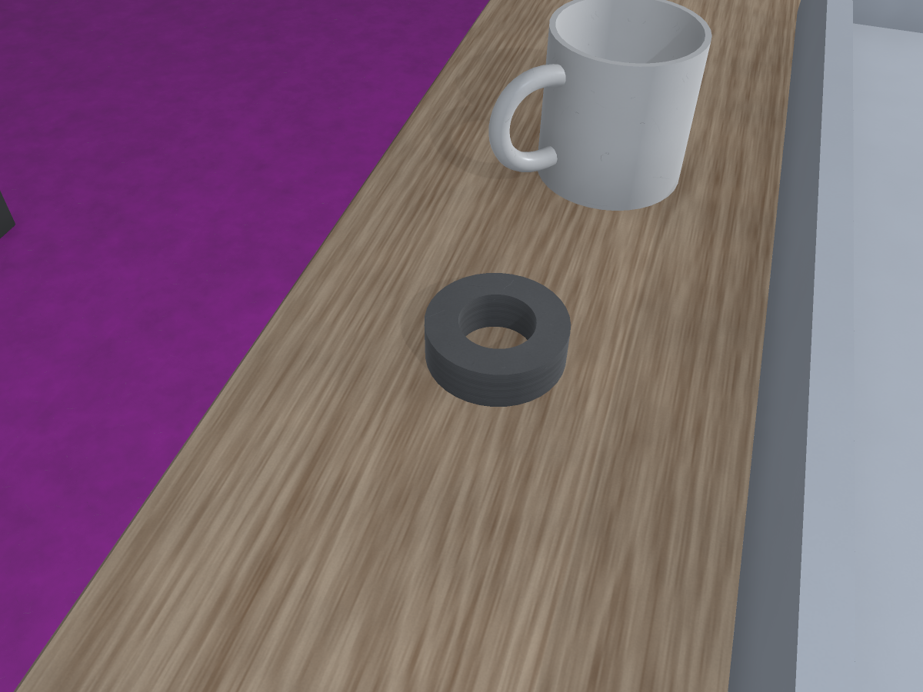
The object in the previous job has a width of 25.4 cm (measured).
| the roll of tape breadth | 5.7 cm |
